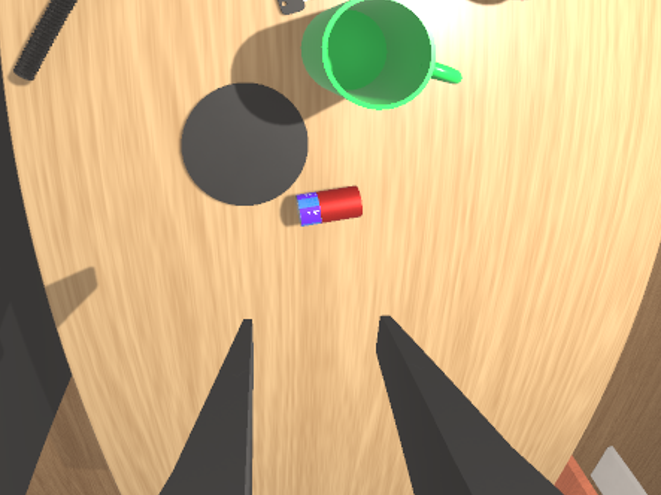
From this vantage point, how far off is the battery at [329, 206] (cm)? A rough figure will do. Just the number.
36
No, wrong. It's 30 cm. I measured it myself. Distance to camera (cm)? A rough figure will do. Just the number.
30
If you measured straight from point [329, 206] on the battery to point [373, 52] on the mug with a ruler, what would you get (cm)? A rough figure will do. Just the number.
11
